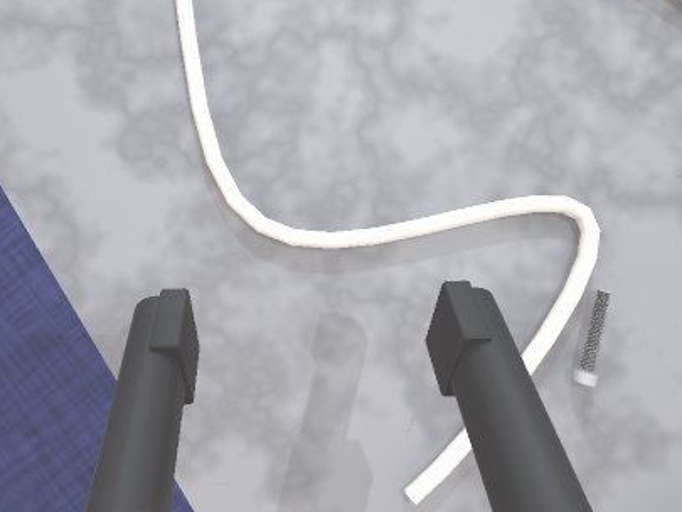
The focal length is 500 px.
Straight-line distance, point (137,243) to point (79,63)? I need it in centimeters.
7.5 cm.
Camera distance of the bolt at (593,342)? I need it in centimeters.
19.7 cm.
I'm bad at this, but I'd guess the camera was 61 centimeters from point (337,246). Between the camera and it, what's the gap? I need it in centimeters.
18.7 cm.
